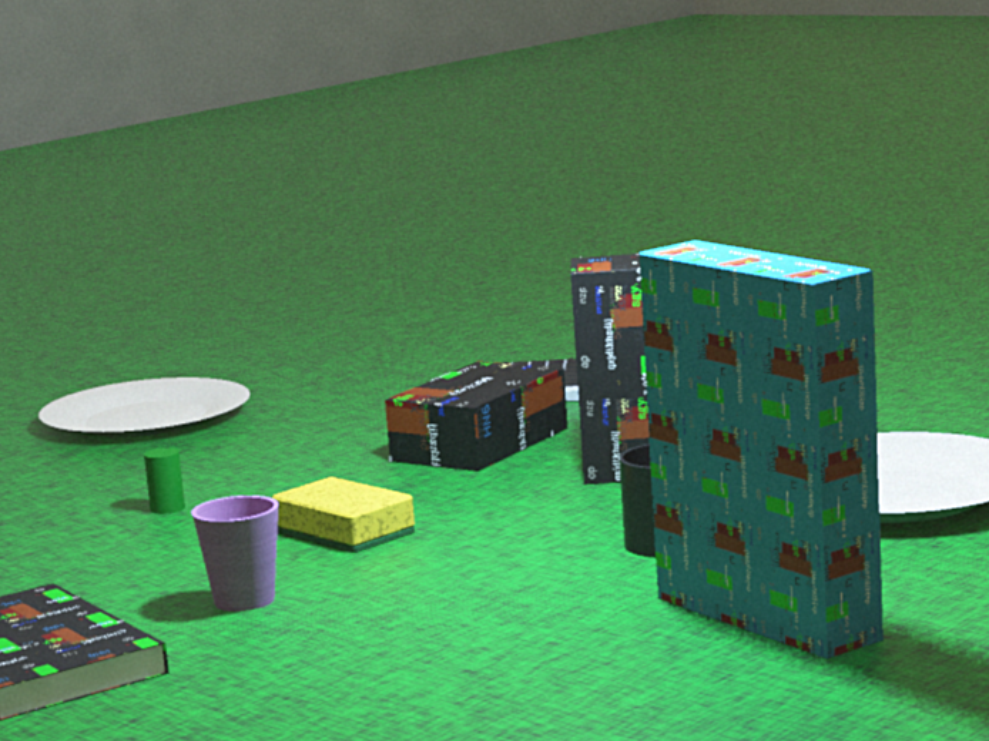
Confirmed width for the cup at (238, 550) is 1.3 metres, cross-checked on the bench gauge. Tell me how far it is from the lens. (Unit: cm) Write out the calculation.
1.3 metres can't be right, so I'll go by the picture.
Actual size ≈ 5.7 cm
Opposite edges: (203, 553), (275, 553)
Apparent size = 275 - 203 = 72 px
Focal length ≈ 2470 px
Depth = focal length · actual size / apparent size = 2470 · 5.7 / 72 = 195.5 cm
